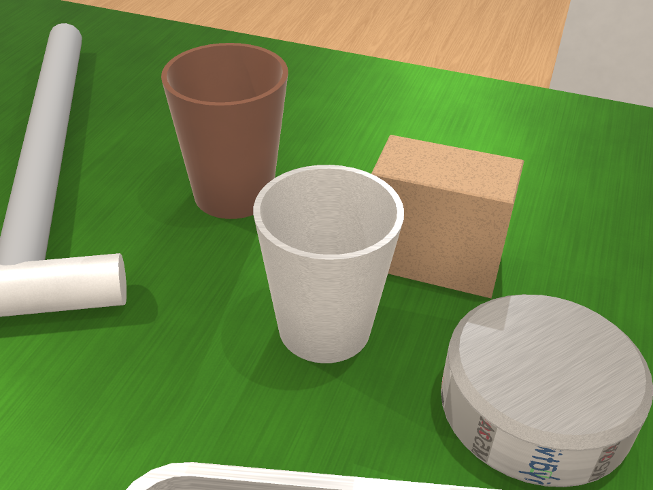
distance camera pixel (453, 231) 38.4 cm.
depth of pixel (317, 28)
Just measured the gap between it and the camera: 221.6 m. About 221.6 cm, going by the photo. Is 221.6 m a typo?
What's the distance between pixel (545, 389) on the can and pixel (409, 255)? 11.2 cm.
